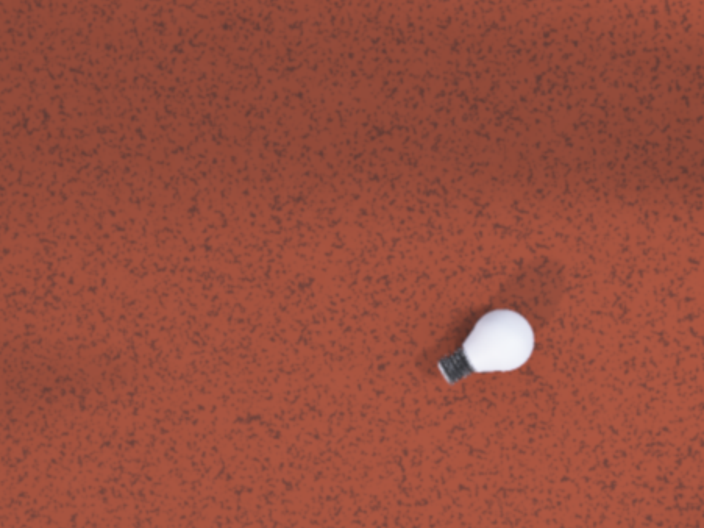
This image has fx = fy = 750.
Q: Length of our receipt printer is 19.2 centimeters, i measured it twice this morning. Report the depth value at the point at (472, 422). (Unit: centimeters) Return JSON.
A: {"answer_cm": 35.1}
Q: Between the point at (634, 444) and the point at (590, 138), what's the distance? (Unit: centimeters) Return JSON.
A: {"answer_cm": 14.5}
